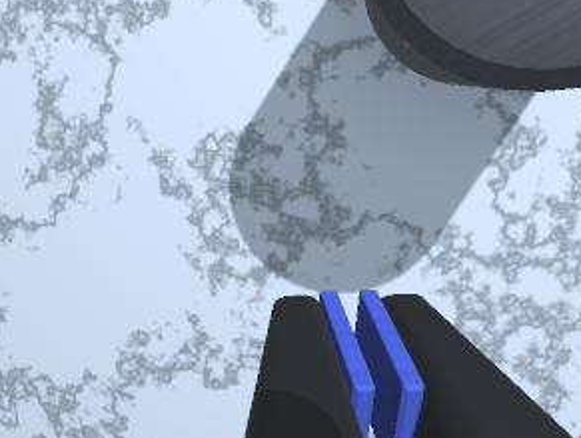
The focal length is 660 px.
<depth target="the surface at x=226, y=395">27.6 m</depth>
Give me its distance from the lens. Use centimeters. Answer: 27.6 m can't be right. It looks like about 27.6 cm.
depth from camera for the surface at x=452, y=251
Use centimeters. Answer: 25.3 cm
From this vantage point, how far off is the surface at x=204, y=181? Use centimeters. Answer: 25.9 cm
